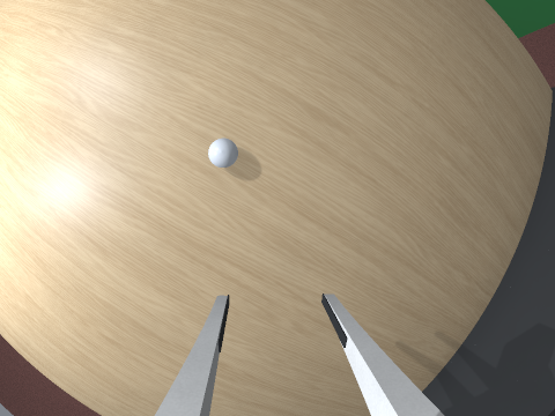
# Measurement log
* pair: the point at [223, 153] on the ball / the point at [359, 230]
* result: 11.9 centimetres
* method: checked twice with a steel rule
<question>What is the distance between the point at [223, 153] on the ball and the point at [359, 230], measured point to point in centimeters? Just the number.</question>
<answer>11.9</answer>
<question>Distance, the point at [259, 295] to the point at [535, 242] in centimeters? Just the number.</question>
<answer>33.2</answer>
